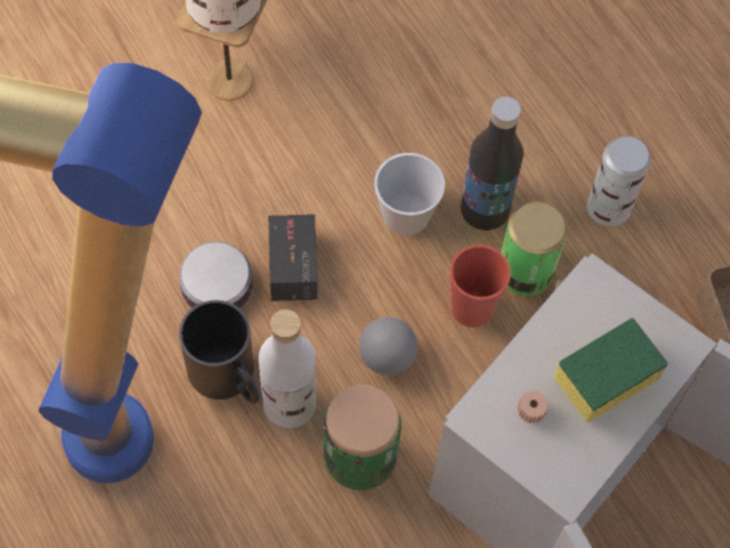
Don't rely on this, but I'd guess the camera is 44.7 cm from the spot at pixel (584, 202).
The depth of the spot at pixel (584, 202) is 185.3 cm.
